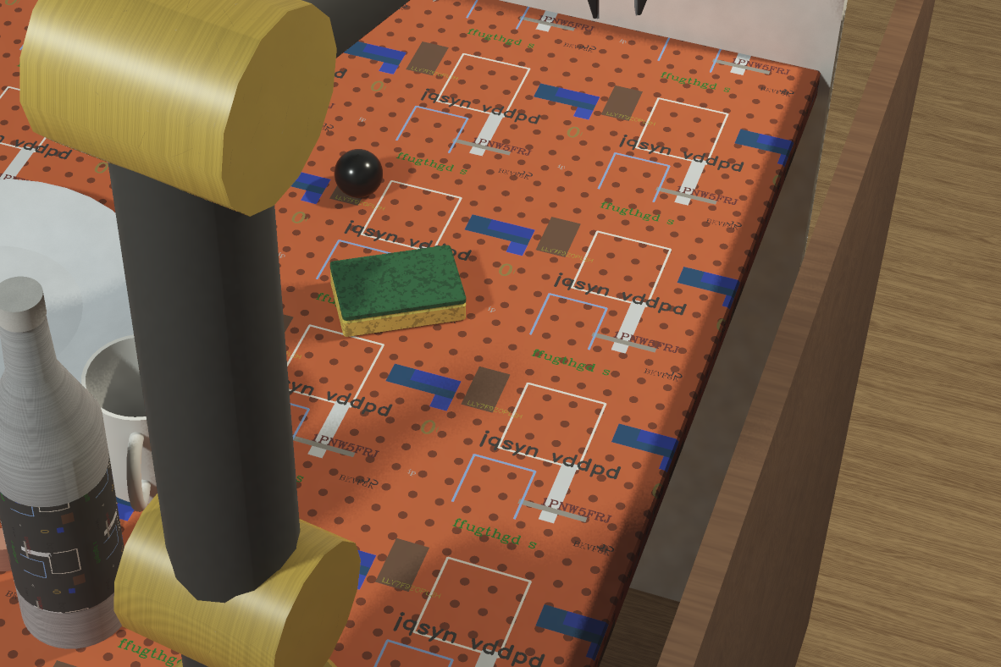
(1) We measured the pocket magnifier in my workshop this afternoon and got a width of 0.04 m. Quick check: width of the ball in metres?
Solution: 0.04 m
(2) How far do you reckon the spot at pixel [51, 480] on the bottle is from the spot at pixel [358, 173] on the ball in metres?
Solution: 0.5 m
